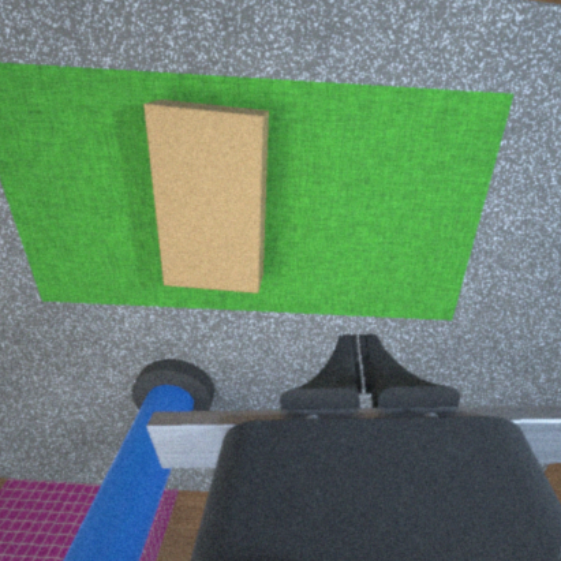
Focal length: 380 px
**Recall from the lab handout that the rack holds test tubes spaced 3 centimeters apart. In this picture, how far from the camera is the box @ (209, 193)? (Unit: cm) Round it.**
30

